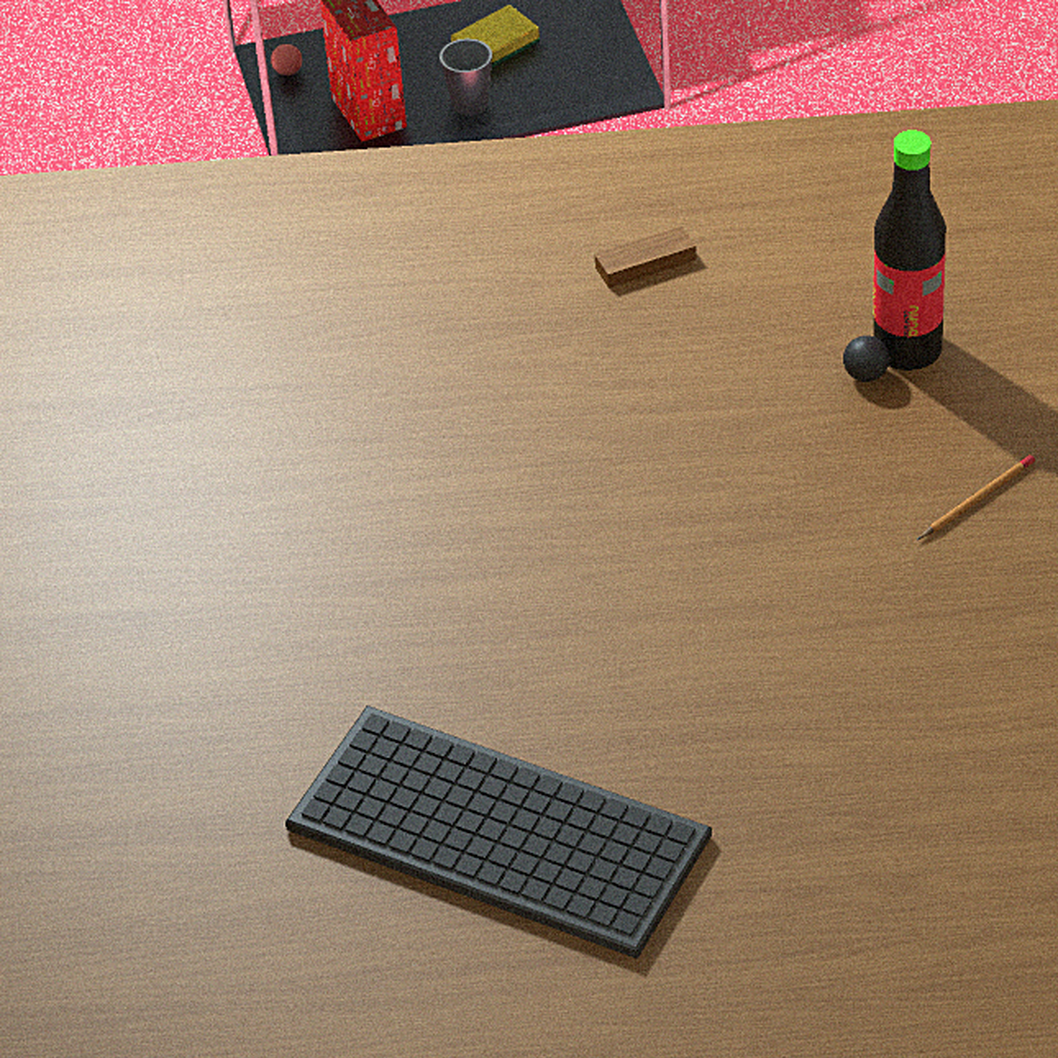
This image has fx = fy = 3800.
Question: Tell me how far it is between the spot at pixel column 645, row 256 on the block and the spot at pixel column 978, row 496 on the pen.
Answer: 40 cm

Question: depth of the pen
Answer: 316 cm

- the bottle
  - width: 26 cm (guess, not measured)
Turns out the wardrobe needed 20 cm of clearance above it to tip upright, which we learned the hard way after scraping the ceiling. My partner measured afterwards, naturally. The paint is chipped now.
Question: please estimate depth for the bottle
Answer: 318 cm

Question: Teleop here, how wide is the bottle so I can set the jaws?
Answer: 6 cm

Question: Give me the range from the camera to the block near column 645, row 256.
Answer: 334 cm

